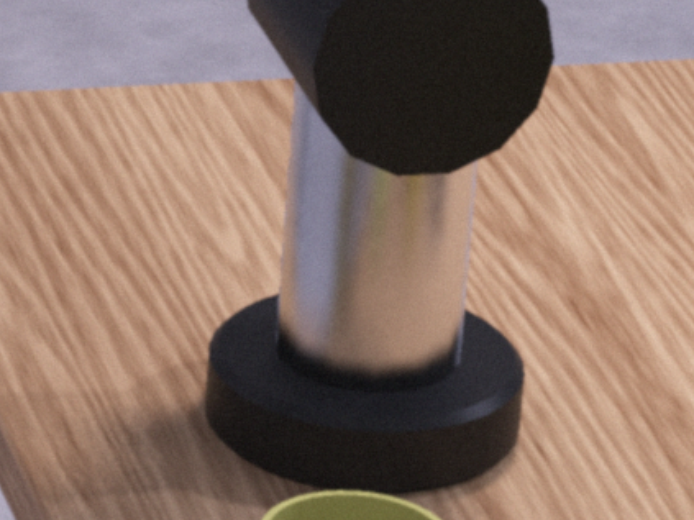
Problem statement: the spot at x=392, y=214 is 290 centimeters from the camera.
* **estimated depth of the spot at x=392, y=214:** 290 centimeters
